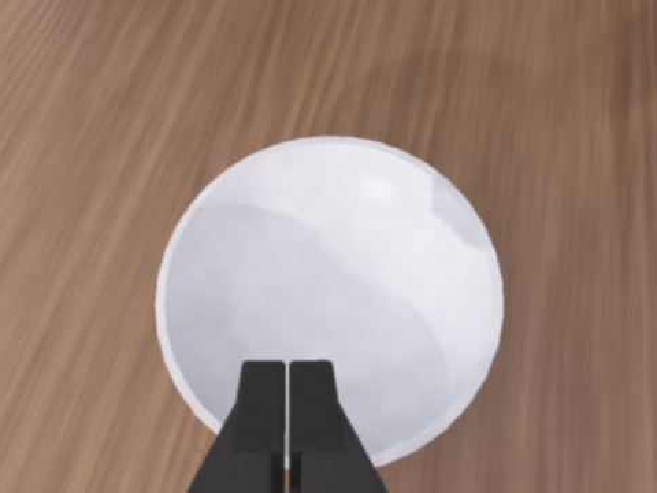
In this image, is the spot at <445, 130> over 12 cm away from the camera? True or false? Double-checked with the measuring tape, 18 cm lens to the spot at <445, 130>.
true
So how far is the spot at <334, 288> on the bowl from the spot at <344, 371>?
3 cm
